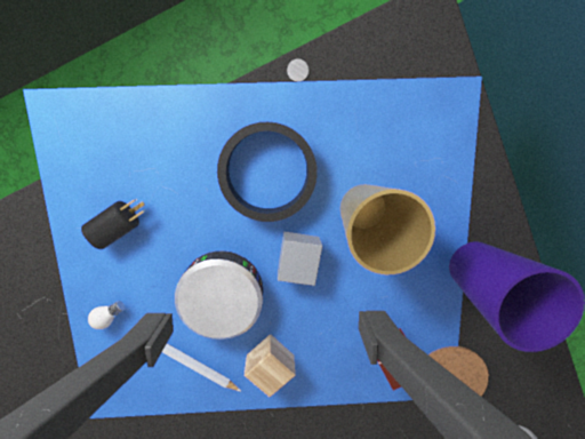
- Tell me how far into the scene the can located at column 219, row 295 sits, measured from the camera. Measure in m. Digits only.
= 0.352
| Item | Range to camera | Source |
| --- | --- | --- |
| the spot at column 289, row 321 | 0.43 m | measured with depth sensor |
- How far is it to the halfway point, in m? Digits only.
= 0.215
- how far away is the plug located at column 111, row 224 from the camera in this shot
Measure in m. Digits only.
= 0.361
